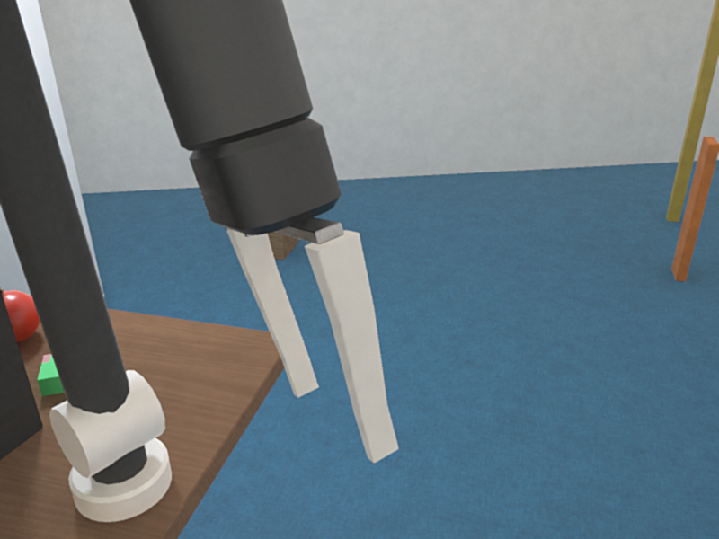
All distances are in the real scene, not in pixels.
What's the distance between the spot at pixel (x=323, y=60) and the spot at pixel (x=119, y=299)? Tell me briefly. About 173.4 centimeters, straight-line.
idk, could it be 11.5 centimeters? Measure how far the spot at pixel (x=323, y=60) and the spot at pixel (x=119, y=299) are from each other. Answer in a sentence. I'd say 173.4 centimeters.
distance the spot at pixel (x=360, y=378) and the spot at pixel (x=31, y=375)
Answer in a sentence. My estimate is 76.2 centimeters.
